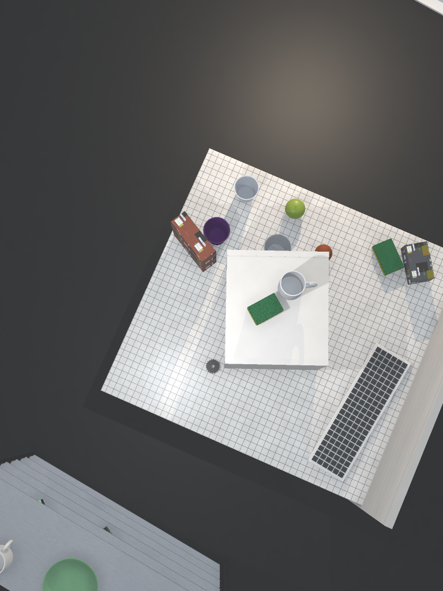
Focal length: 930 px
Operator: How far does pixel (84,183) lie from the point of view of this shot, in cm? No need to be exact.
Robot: 385
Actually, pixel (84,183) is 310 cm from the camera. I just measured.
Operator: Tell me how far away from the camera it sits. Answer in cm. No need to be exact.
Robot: 310
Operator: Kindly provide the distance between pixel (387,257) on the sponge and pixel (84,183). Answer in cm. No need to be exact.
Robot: 117
